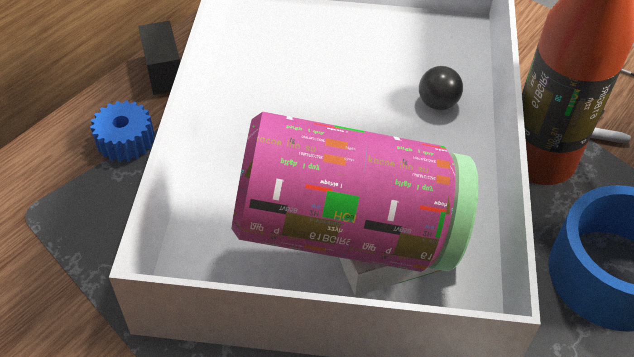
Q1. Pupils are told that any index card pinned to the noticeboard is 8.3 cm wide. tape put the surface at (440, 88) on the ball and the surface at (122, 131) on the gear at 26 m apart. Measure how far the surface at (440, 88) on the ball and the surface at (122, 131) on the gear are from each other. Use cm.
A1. I think there's been a mix-up: it looks like 26 cm, not 26 m.

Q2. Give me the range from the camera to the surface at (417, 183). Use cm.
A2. About 45 cm

